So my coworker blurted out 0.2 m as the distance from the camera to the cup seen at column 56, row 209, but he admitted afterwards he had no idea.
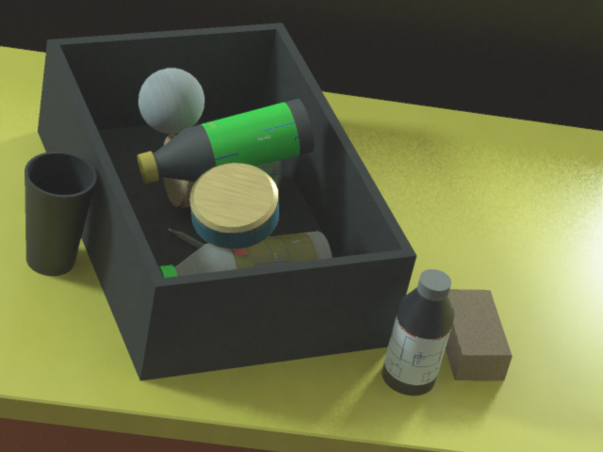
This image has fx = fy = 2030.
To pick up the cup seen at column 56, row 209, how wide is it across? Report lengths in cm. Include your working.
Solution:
Depth ≈ 194.6 cm
Edges: (25, 213), (87, 213)
Size in pixels = 87 − 25 = 62 px
True size = depth × size in pixels ÷ focal length = 194.6 × 62 ÷ 2030 = 5.9 cm
